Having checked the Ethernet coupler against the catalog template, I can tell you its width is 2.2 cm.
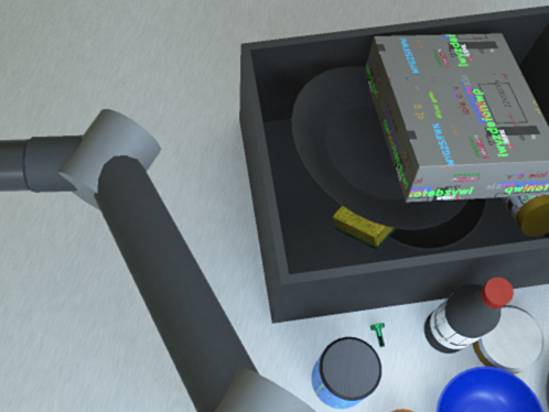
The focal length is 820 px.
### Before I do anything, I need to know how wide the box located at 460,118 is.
17.8 cm

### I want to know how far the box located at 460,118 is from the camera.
91 cm

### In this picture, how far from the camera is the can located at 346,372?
96 cm

